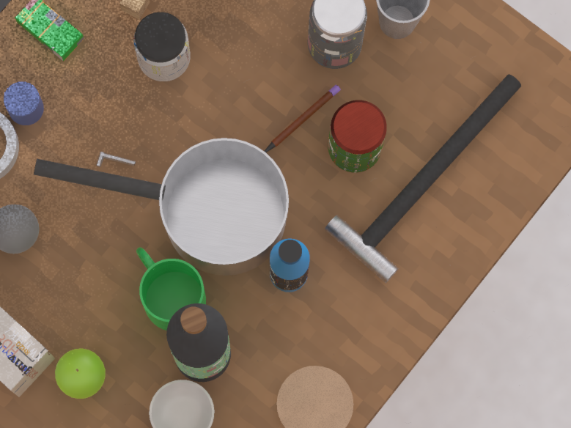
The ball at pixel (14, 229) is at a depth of 7 ft.
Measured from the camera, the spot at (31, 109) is 8 ft away.
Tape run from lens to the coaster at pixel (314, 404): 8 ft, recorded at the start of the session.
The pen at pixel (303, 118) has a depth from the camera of 8 ft.
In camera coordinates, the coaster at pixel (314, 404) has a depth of 8 ft.
